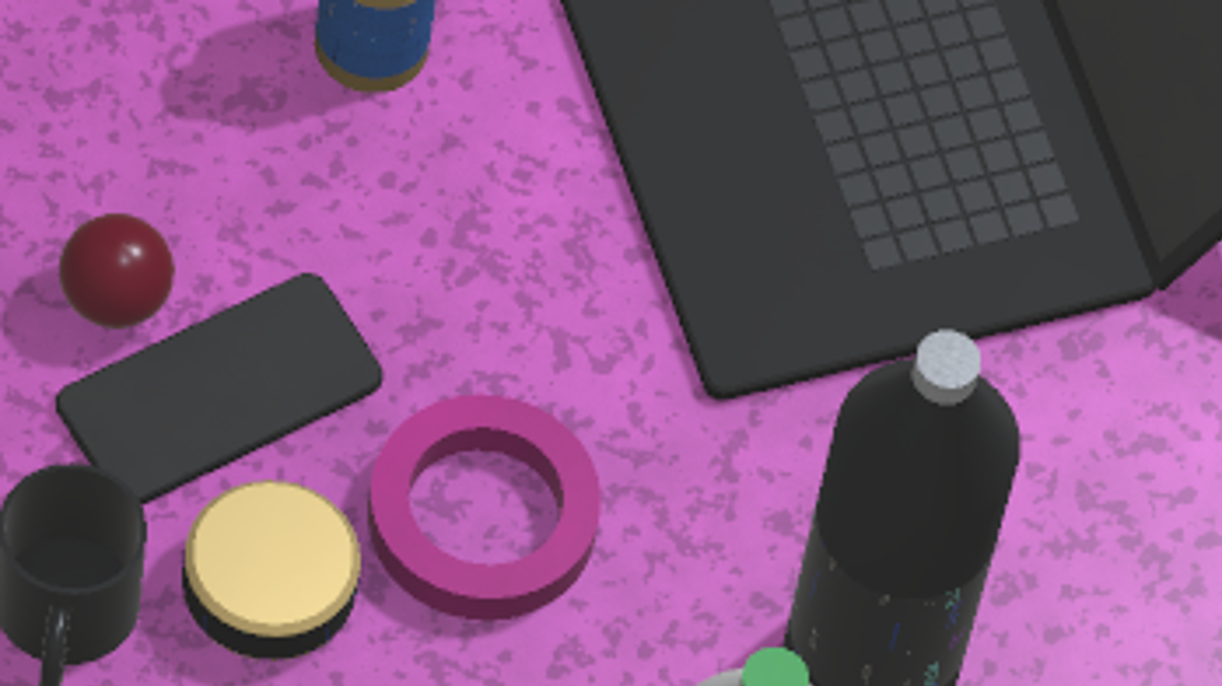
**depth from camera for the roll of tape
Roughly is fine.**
14 ft

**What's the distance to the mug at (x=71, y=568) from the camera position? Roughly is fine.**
14 ft

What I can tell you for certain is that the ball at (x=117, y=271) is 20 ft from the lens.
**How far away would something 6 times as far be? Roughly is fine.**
120 ft

